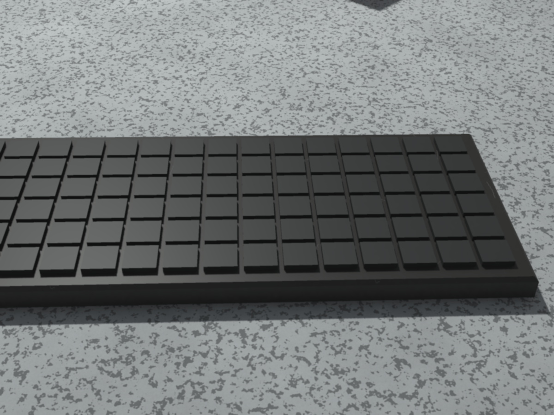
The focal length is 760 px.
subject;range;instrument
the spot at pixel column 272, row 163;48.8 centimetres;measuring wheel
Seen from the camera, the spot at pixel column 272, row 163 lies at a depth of 48.8 centimetres.
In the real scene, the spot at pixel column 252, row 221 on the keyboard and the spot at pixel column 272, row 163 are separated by 6.5 centimetres, point to point.
